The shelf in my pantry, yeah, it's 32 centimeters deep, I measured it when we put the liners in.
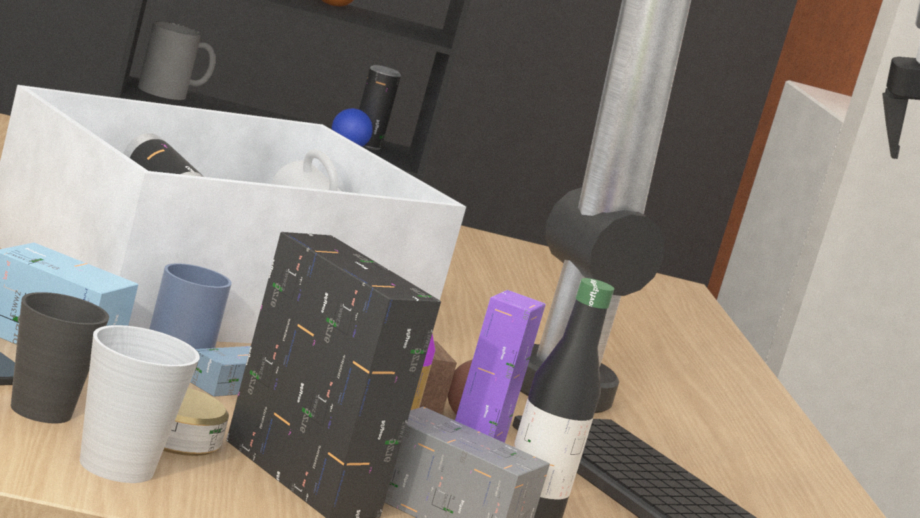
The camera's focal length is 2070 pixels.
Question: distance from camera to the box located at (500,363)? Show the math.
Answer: True size ≈ 5.0 cm
Opposite edges: (474, 357), (525, 372)
Size in the image = √((525 − 474)² + (372 − 357)²) = 53 px
Depth = focal length × true size ÷ size in the image = 2070 × 5.0 ÷ 53 = 195.3 cm
